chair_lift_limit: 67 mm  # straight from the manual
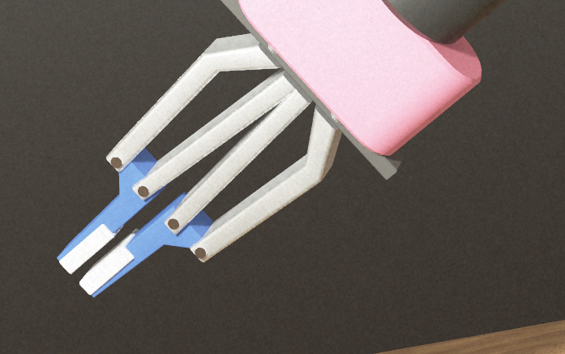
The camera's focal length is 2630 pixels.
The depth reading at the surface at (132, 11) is 1485 mm.
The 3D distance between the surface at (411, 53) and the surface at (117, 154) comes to 125 mm.
